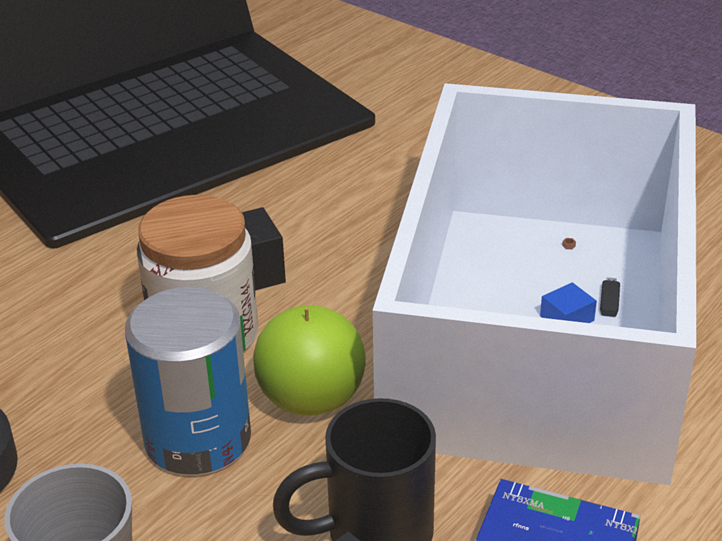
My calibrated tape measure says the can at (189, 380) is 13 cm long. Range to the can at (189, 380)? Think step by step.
Actual size = 13.0 cm (given)
Endpoints: (177, 288), (201, 474)
Size in pixels = √((201 − 177)² + (474 − 288)²) = 188 px
Focal length ≈ 1270 px
Distance = focal length × actual size / size in pixels = 1270 × 13.0 / 188 = 87.8 cm
